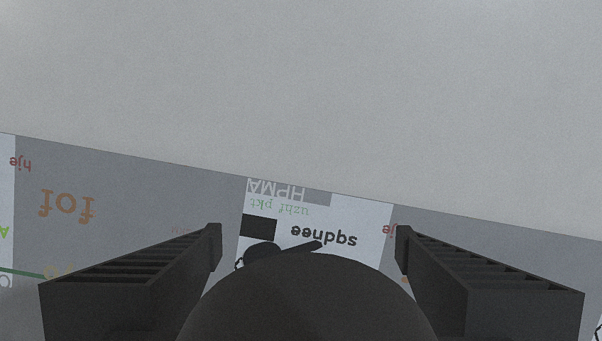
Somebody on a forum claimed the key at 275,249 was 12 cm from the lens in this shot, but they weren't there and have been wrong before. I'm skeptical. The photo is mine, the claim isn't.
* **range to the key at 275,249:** 27.6 cm
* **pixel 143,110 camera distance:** 26.5 cm
